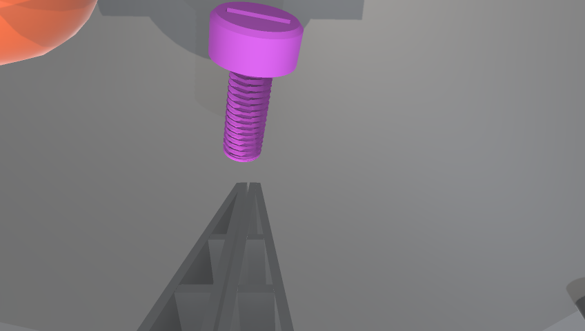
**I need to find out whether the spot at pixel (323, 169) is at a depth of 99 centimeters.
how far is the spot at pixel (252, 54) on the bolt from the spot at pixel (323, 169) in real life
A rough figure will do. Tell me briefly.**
About 8 centimeters.

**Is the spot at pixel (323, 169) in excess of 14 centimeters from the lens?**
yep

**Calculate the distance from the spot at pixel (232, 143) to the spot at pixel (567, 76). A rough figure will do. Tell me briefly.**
Approximately 13 centimeters.

